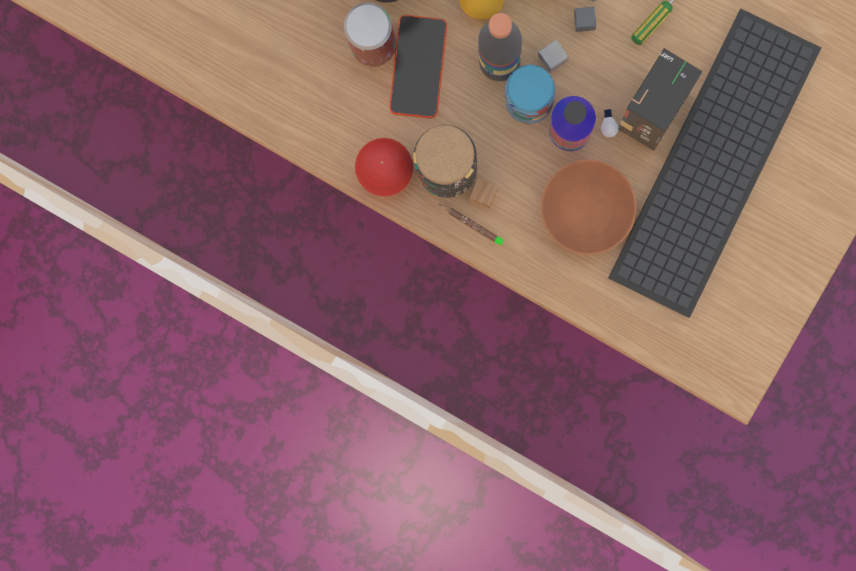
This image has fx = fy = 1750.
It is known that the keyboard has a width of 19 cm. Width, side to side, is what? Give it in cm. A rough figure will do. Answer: 19 cm
